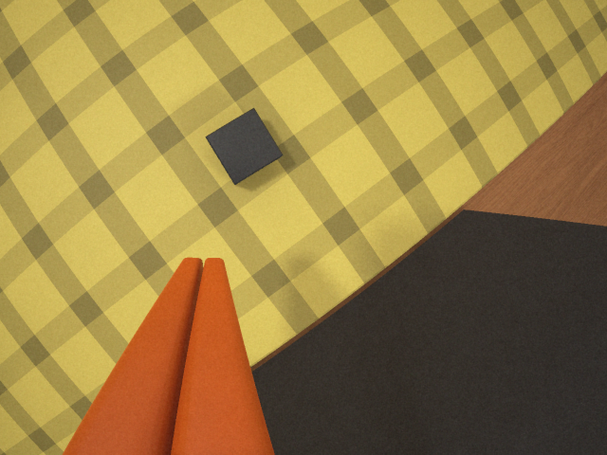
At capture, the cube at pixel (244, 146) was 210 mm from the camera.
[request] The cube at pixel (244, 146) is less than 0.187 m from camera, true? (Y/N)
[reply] N
